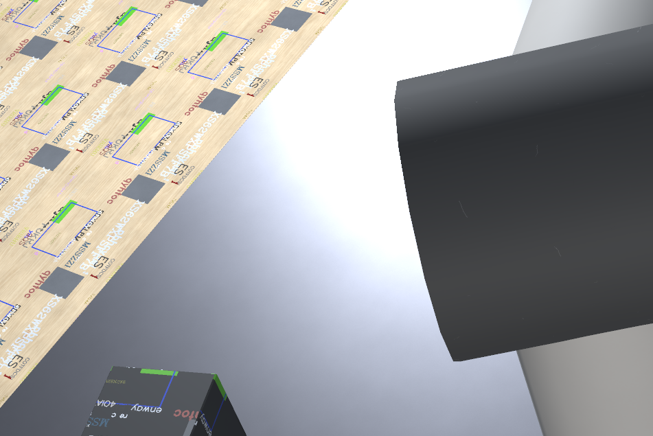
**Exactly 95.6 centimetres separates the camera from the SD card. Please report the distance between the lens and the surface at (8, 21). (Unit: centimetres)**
311.2

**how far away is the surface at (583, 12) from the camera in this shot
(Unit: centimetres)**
68.5

